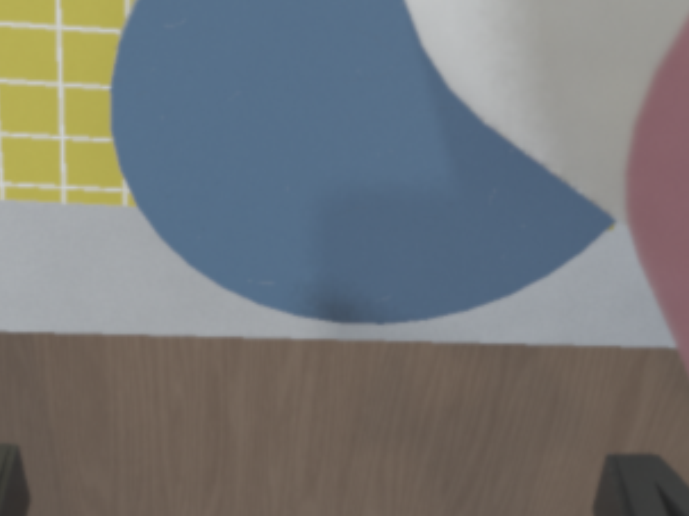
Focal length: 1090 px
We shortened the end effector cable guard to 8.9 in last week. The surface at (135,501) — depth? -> roughly 51.6 in
